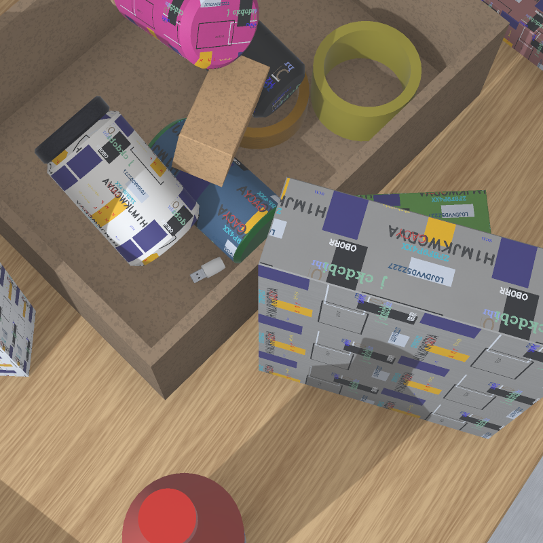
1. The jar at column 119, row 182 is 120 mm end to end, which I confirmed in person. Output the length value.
120 mm
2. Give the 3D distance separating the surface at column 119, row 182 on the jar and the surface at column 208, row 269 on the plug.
Roughly 127 mm
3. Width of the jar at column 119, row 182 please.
Roughly 70 mm
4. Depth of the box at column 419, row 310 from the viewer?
Roughly 573 mm
